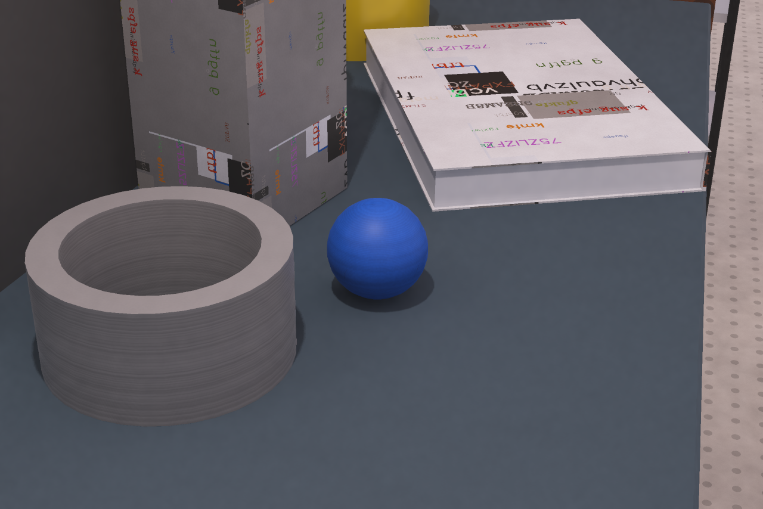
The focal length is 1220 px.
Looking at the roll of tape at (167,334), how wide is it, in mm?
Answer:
96
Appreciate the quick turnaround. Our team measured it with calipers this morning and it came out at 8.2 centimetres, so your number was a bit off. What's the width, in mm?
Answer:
82
